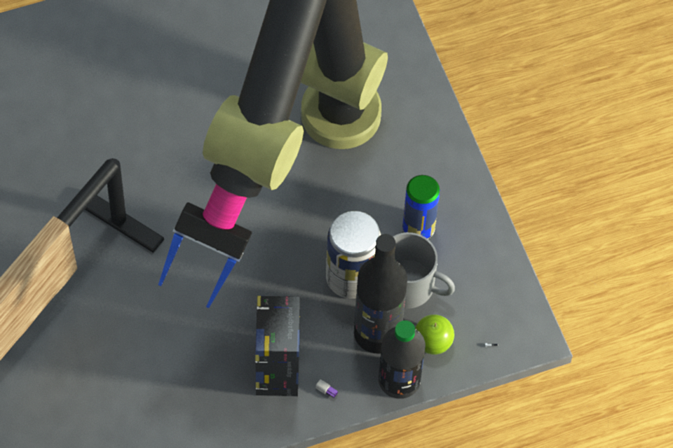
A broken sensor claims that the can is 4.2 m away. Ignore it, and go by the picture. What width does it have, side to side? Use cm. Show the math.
Depth ≈ 371.2 cm
Edge pixels: (404, 204), (436, 208)
Size in the image = √((436 − 404)² + (208 − 204)²) = 32 px
Focal length ≈ 2340 px
True size = depth × size in the image ÷ focal length = 371.2 × 32 ÷ 2340 = 5.1 cm
